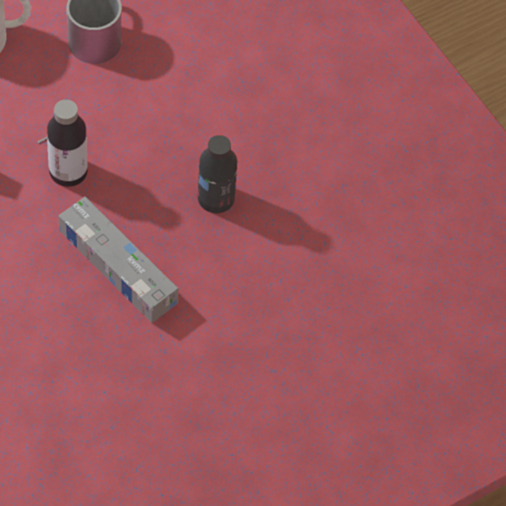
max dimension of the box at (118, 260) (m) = 0.19
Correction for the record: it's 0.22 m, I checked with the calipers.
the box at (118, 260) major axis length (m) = 0.22
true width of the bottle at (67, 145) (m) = 0.06
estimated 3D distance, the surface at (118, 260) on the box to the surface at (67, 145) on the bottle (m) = 0.19
